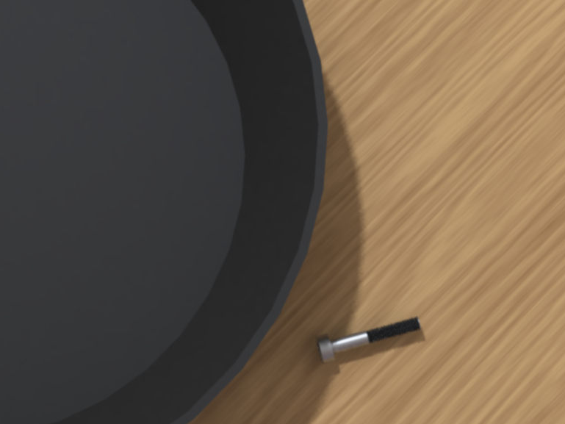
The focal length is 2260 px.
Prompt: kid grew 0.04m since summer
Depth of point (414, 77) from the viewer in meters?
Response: 0.759m

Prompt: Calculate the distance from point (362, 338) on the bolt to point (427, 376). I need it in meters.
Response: 0.026m

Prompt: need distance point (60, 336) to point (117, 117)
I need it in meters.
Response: 0.076m

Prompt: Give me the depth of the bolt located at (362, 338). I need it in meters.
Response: 0.734m

